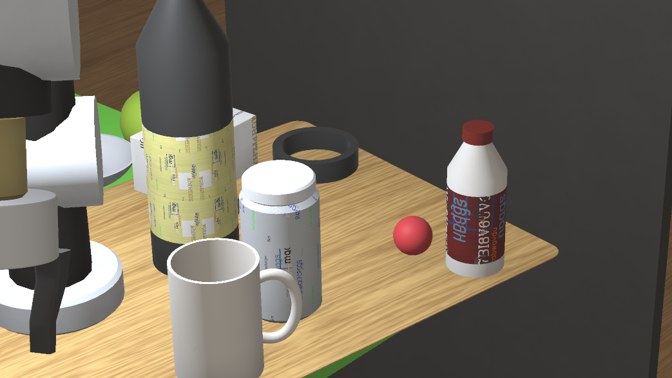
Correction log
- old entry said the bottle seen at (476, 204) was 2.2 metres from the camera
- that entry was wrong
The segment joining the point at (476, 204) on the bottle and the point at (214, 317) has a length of 0.3 metres.
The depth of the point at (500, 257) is 1.6 metres.
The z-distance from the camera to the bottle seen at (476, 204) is 1.6 metres.
